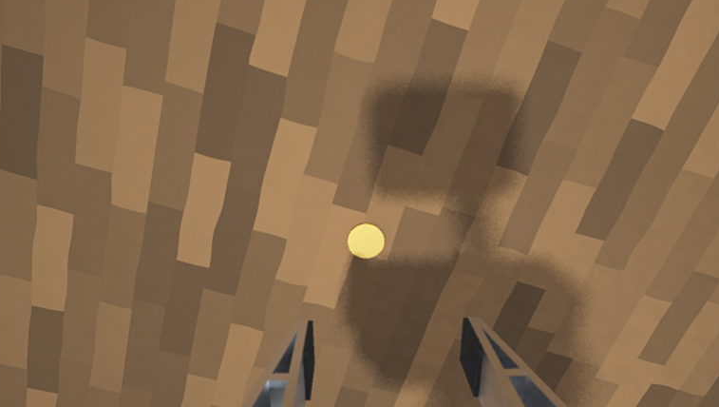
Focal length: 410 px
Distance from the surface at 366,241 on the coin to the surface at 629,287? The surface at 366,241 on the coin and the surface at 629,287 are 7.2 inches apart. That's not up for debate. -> 7.2 inches.
